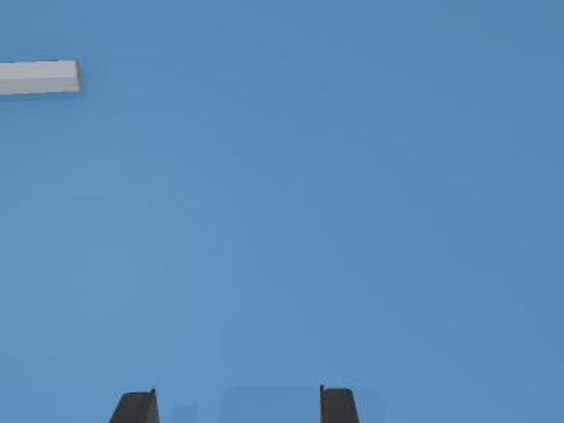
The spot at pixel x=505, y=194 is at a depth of 167mm.
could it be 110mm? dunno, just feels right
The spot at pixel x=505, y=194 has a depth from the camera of 167mm.
